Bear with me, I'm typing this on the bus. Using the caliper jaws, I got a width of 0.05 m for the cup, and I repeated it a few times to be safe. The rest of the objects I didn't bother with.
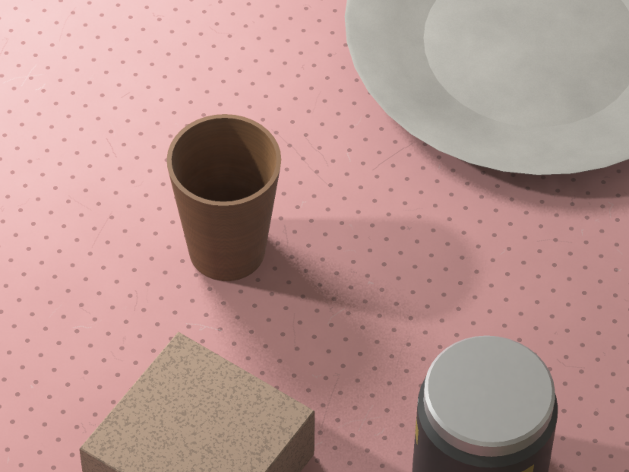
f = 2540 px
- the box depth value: 1.14 m.
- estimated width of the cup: 0.05 m.
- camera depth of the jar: 1.11 m.
